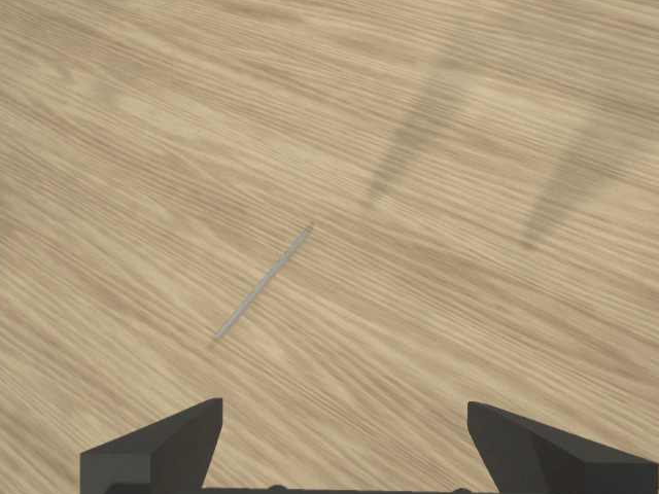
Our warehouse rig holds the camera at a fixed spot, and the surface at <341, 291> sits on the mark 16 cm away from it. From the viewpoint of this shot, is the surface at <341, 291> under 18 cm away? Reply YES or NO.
YES
